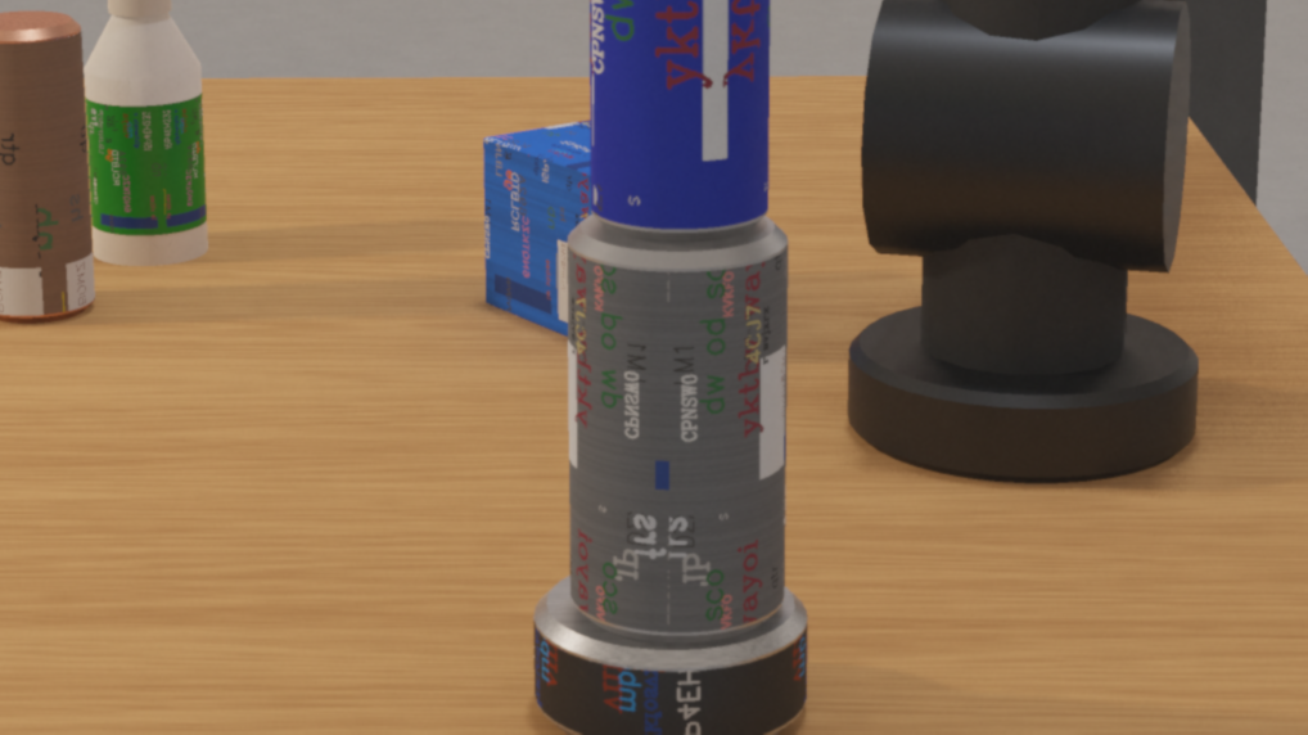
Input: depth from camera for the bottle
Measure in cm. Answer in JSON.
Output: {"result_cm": 144}
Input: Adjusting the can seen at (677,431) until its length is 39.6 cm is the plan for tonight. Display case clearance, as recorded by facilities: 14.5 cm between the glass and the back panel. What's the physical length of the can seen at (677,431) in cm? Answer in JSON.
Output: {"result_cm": 12.2}
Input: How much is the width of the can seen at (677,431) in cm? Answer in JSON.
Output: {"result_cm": 6.4}
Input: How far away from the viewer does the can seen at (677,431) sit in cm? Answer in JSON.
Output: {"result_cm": 89.4}
